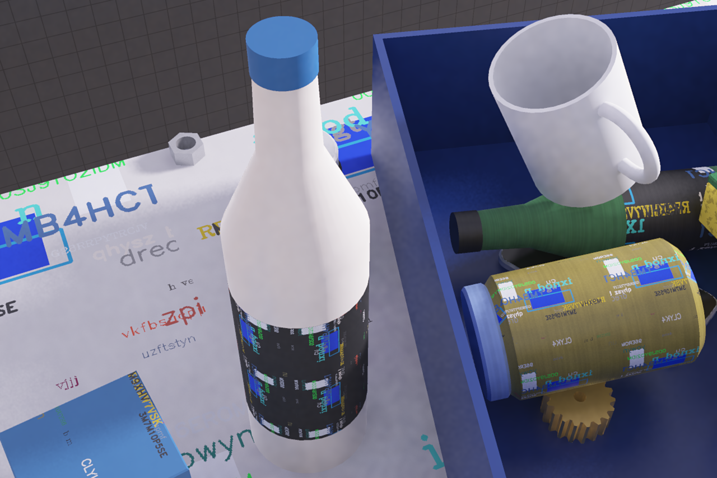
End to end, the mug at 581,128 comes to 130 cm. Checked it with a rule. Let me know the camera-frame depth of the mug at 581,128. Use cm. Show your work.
130 cm can't be right, so I'll go by the picture.
Physical size ~ 13.0 cm
Edges: (537, 21), (603, 202)
Size in the image = sqrt((603 - 537)**2 + (202 - 21)**2) = 193 px
Focal length ~ 940 px
Distance from the camera = focal length * physical size / size in the image = 940 * 13.0 / 193 = 63.3 cm
